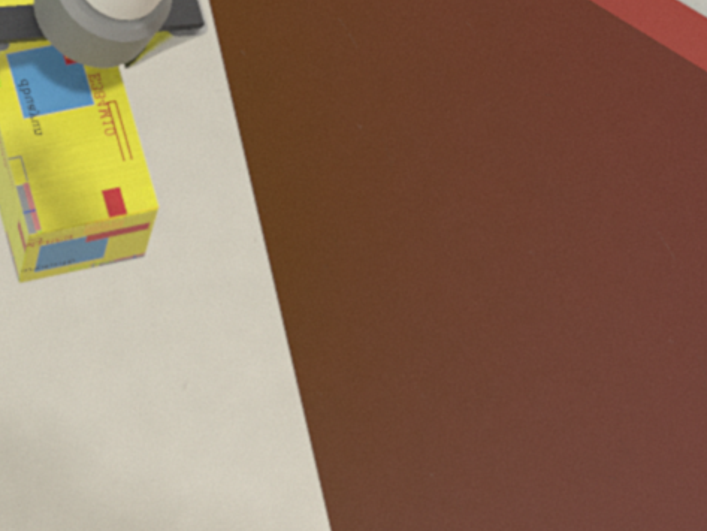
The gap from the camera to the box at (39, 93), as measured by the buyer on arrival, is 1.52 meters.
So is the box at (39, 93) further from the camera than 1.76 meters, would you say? no
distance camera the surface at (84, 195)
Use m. 1.51 meters
